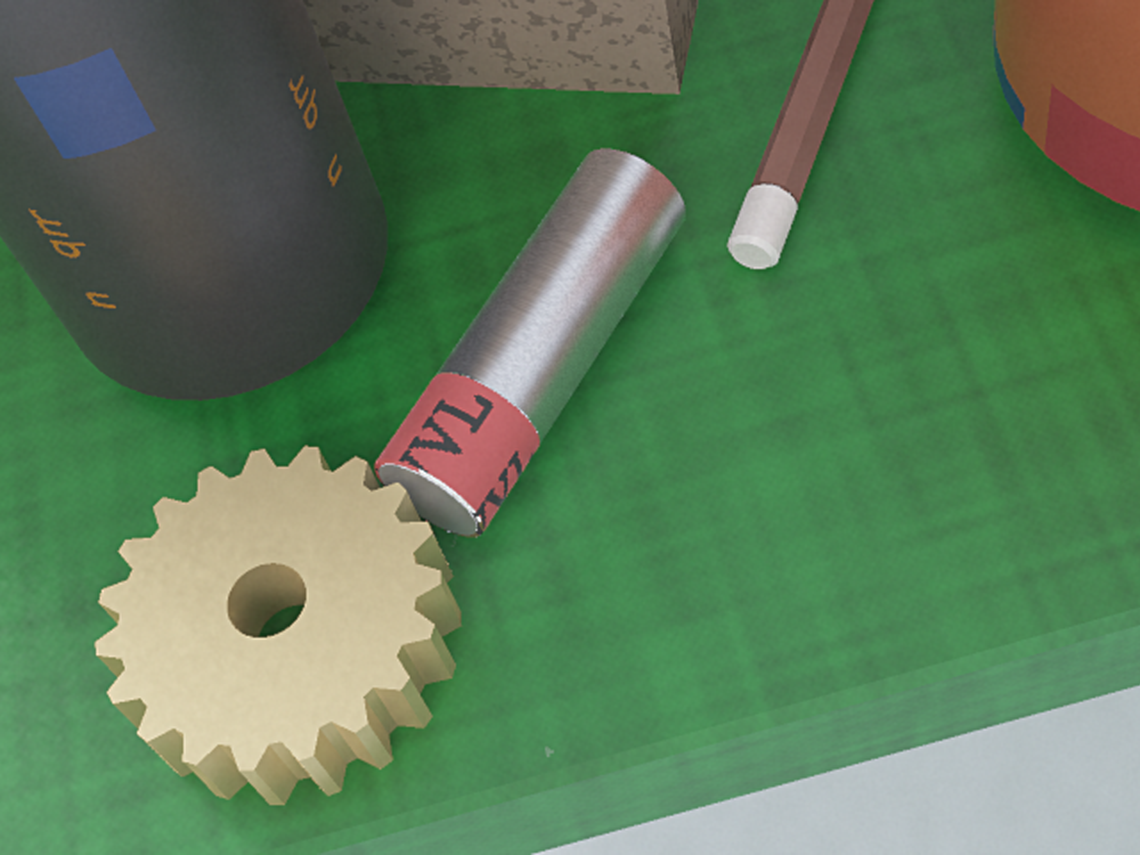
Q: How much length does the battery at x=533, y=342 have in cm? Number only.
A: 7.2
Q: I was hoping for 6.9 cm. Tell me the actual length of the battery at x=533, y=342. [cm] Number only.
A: 7.2
